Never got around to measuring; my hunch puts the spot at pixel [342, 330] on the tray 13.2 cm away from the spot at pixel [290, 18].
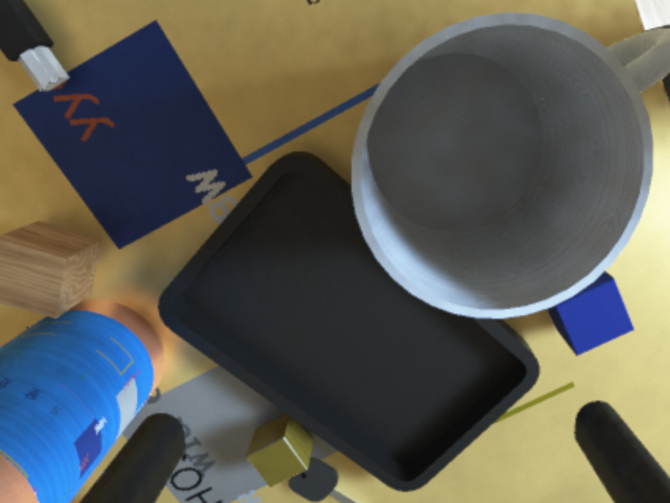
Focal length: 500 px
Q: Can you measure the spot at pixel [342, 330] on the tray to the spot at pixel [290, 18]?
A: Roughly 15.6 cm
